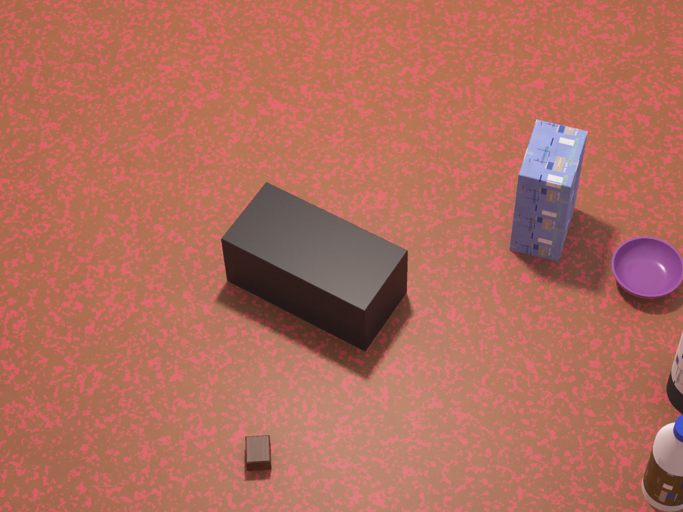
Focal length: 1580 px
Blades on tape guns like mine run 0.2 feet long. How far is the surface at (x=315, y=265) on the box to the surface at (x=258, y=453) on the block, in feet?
0.8
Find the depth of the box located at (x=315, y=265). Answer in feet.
6.4
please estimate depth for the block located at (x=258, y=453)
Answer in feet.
6.2
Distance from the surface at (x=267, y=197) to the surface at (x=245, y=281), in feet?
0.4
